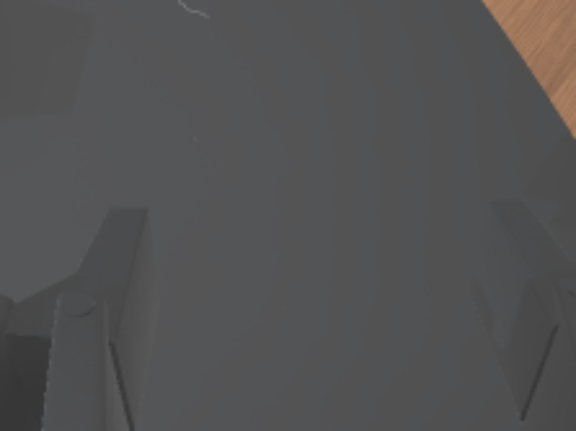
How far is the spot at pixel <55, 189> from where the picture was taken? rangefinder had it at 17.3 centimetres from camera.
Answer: 17.3 centimetres
